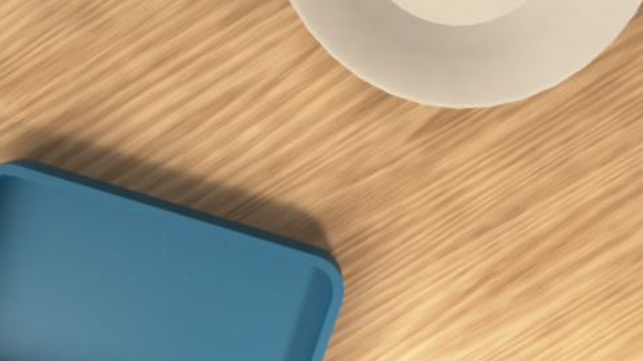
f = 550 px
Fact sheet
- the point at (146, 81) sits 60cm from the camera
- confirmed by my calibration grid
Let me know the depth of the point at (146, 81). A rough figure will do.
Depth: 60cm.
